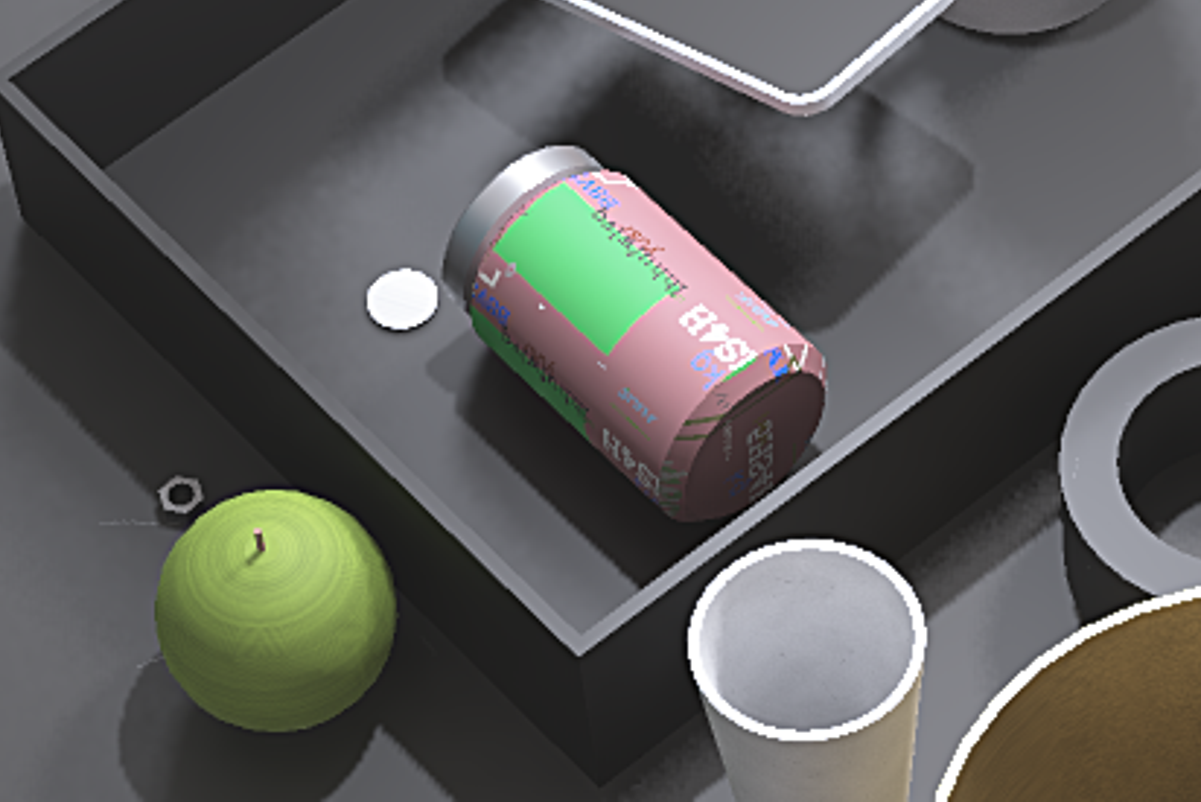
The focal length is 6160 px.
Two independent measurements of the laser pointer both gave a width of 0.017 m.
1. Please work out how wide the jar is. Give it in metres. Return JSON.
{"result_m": 0.07}
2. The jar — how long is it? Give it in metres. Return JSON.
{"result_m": 0.13}
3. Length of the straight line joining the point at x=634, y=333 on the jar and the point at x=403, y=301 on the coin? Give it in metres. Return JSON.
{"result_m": 0.12}
